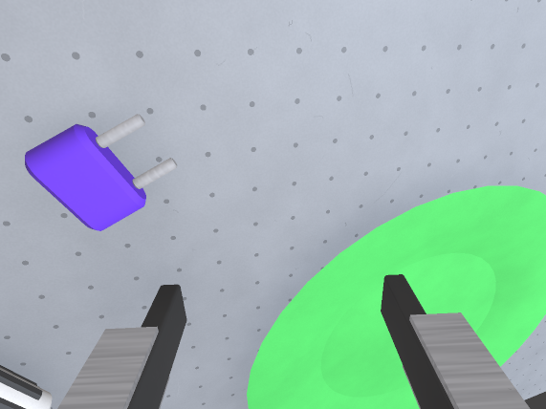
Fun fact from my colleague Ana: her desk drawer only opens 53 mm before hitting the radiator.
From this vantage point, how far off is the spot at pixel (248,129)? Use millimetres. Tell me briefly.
Depth: 137 mm.
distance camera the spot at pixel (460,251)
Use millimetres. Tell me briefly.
Roughly 214 mm.
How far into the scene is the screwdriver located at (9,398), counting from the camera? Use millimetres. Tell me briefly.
Roughly 150 mm.
